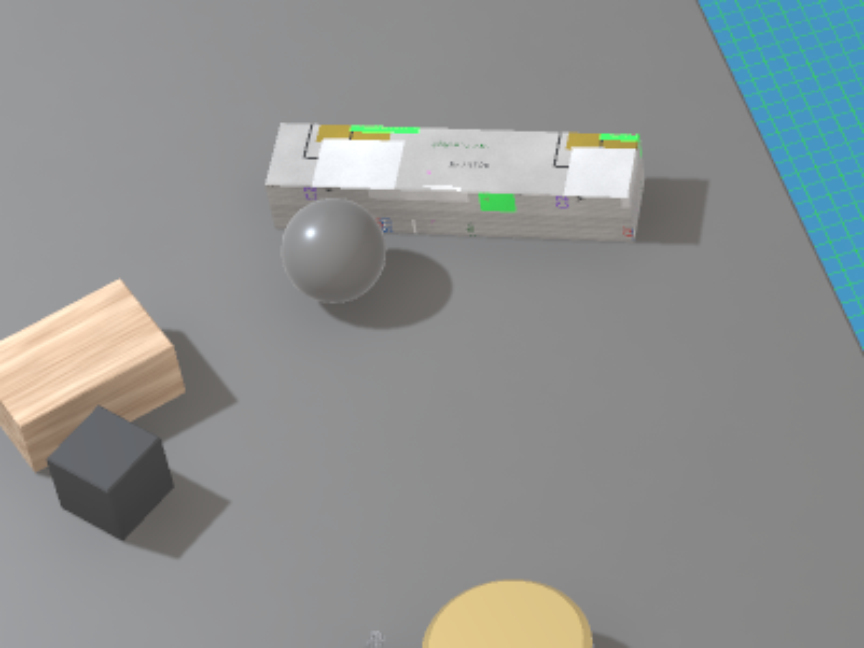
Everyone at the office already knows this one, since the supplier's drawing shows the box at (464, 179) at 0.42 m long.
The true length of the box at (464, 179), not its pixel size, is 0.42 m.
